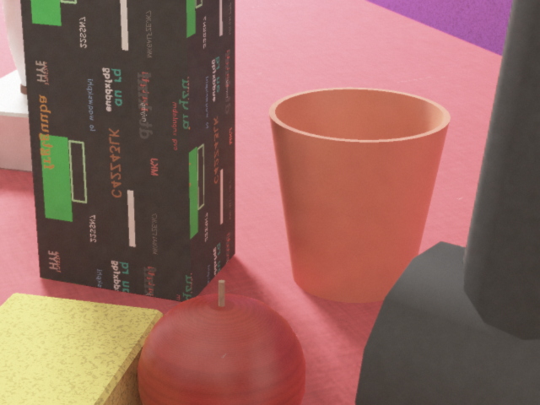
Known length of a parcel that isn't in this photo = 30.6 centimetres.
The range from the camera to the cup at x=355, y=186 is 54.1 centimetres.
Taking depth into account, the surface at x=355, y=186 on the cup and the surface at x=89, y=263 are 14.4 centimetres apart.
